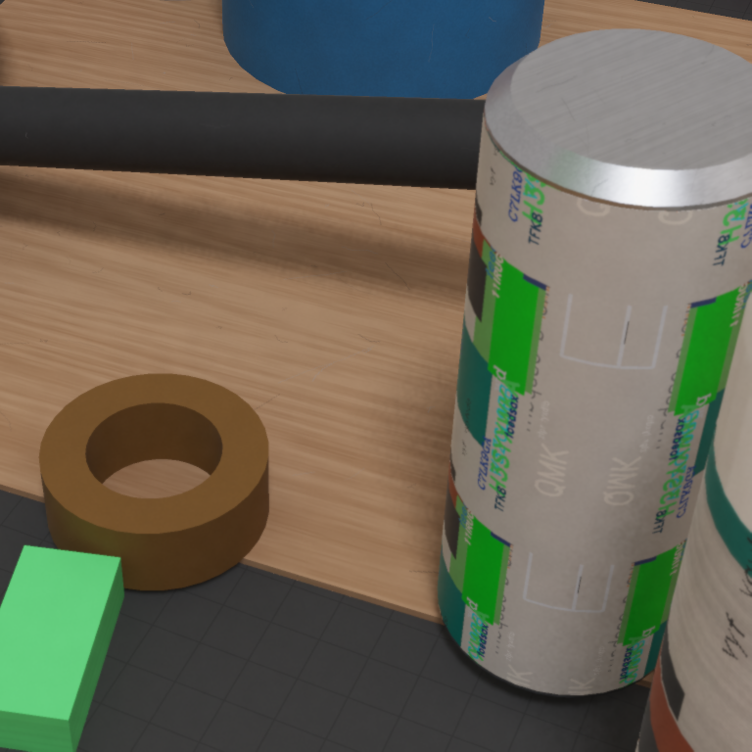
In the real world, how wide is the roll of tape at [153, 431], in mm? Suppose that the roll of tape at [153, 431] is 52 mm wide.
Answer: 52 mm.
